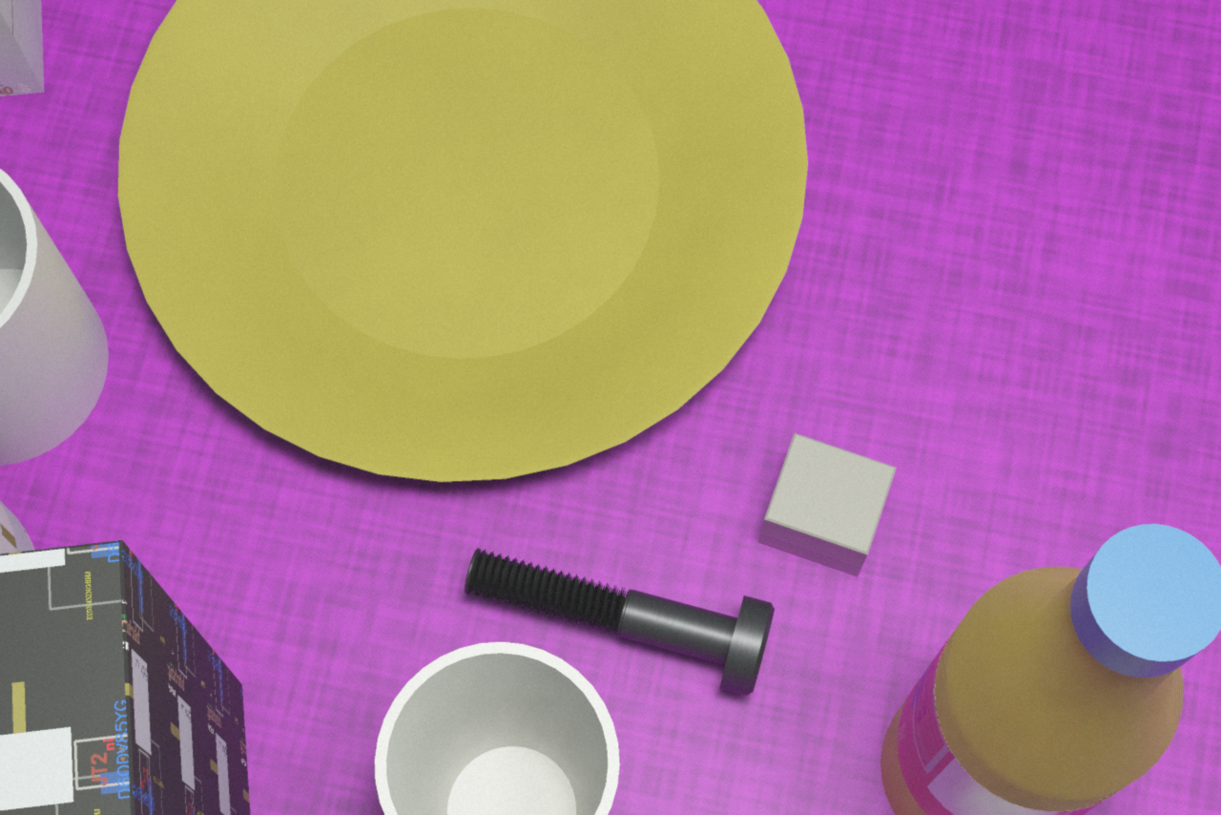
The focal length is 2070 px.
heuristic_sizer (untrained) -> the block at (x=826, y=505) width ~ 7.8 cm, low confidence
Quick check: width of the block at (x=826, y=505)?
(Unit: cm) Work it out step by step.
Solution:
Distance ≈ 65.7 cm
Endpoints: (776, 488), (878, 522)
Size in pixels = √((878 - 776)² + (522 - 488)²) = 108 px
Actual size = distance × size in pixels / focal length = 65.7 × 108 / 2070 = 3.4 cm
